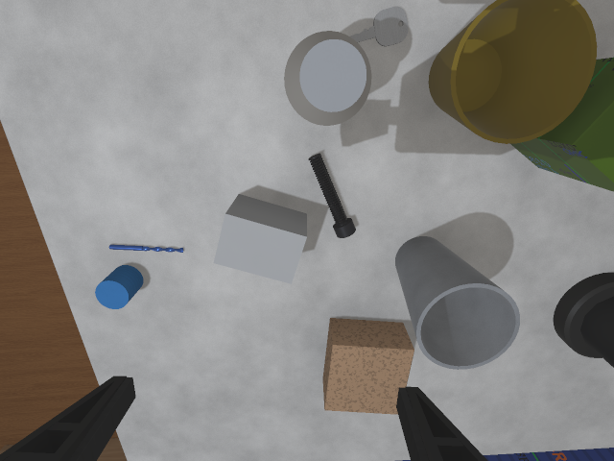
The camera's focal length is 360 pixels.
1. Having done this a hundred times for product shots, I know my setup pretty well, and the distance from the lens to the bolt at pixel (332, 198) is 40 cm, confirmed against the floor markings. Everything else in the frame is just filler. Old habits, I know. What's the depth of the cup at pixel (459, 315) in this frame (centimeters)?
38.3
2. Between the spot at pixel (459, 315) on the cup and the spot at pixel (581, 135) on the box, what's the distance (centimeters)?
20.2
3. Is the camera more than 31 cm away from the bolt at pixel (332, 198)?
Yes.
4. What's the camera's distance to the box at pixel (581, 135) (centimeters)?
27.3
